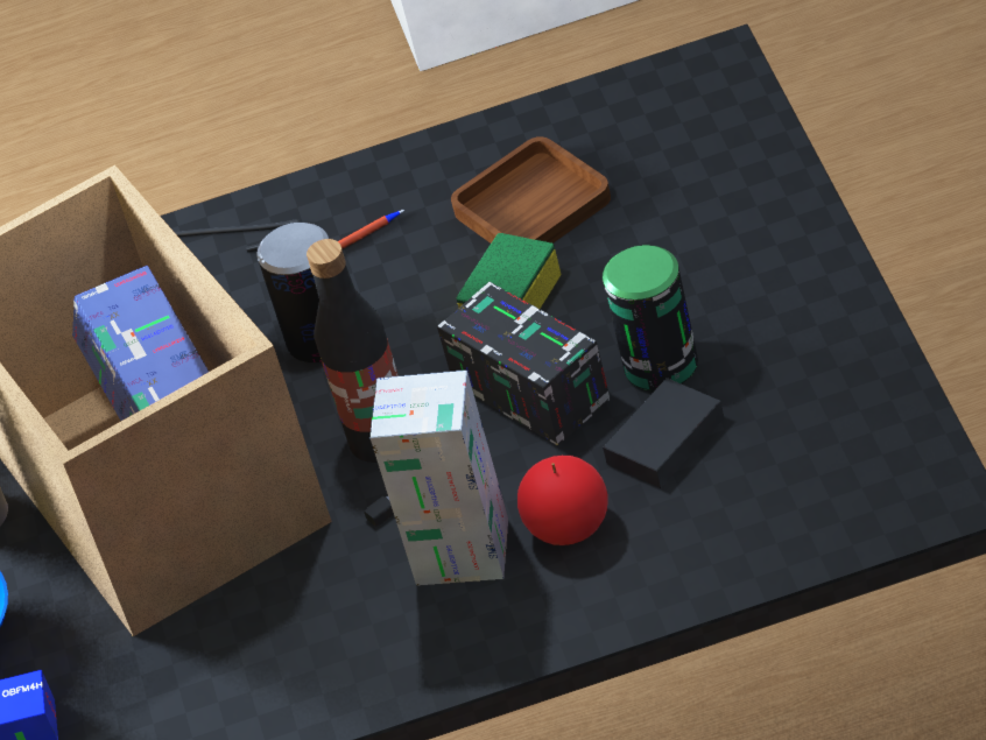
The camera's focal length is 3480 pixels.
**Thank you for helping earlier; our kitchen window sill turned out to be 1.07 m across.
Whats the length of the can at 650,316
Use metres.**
0.12

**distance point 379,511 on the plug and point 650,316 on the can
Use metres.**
0.29

